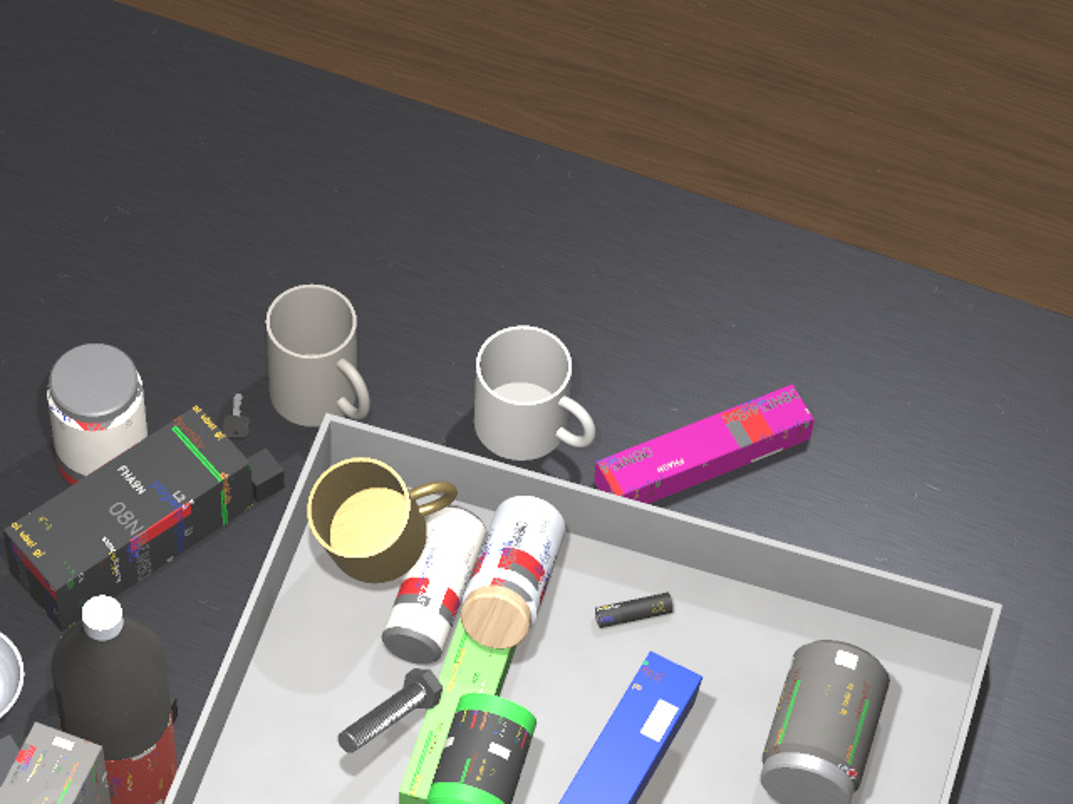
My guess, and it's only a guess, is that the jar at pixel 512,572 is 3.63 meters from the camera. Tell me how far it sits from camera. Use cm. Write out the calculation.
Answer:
Real size ≈ 6.1 cm
Edge pixels: (478, 560), (547, 584)
Size in pixels = sqrt((547 - 478)^2 + (584 - 560)^2) = 73 px
Focal length ≈ 3480 px
Depth = focal length * real size / size in pixels = 3480 * 6.1 / 73 = 290.8 cm
